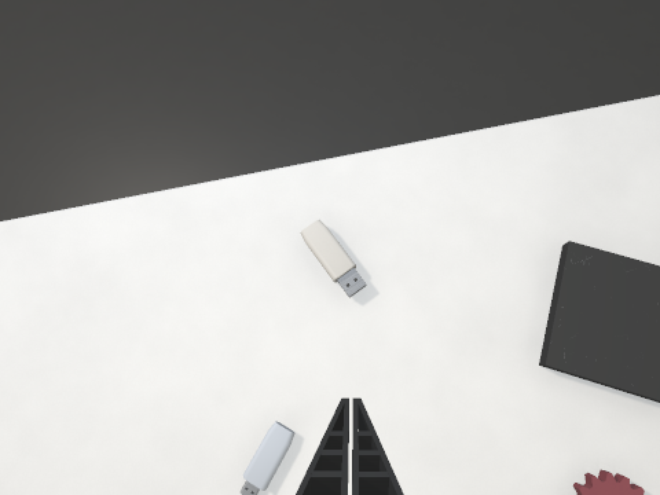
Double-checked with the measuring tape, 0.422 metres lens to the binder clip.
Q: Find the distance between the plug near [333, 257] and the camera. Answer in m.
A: Approximately 0.242 metres.
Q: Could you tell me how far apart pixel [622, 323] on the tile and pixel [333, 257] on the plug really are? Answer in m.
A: I get 0.159 metres.
